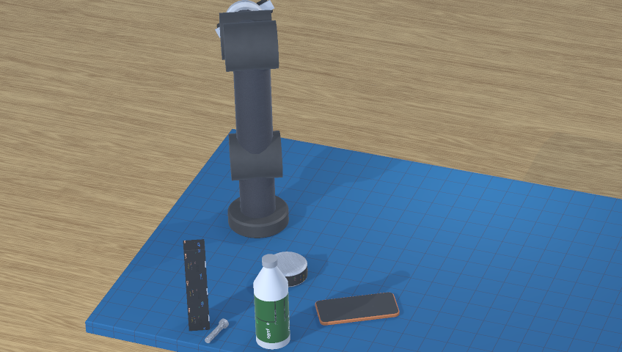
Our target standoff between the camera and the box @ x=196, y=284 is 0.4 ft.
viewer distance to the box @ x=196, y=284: 15.4 ft
